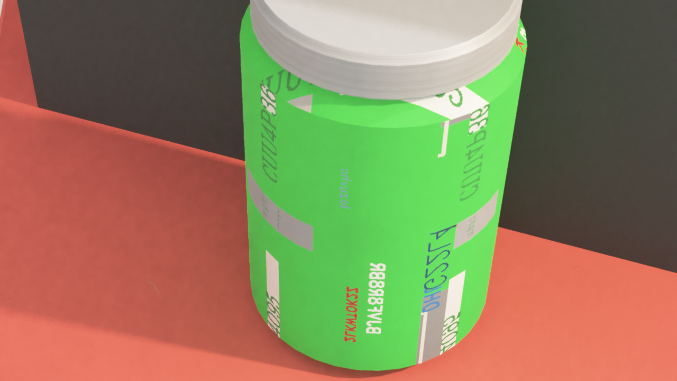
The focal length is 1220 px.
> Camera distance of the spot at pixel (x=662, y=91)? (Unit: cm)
38.2 centimeters
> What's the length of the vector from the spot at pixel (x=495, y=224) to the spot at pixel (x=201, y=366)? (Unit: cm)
10.6 centimeters
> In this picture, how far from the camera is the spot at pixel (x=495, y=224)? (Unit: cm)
37.9 centimeters
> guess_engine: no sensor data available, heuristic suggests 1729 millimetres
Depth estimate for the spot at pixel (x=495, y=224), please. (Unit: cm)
37.9 centimeters
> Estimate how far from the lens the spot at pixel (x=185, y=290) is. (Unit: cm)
42.1 centimeters
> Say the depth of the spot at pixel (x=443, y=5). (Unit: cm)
32.4 centimeters
